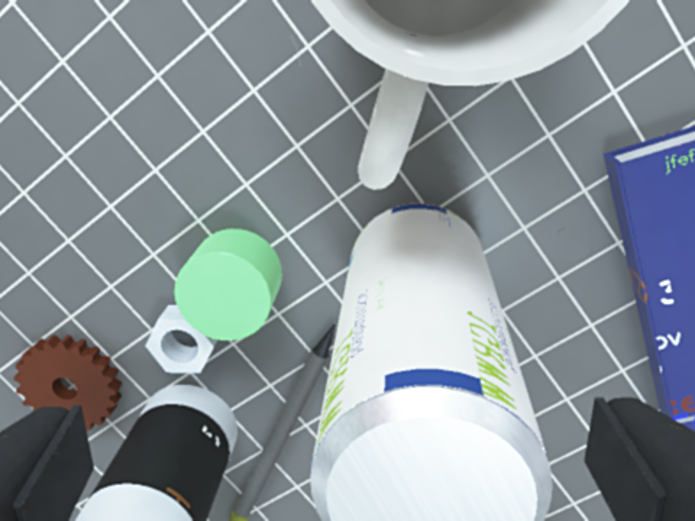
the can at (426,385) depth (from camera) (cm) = 13
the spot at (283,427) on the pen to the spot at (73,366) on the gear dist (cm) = 10
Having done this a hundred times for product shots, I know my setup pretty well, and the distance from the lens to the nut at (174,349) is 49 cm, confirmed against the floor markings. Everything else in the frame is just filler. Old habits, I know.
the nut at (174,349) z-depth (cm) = 49
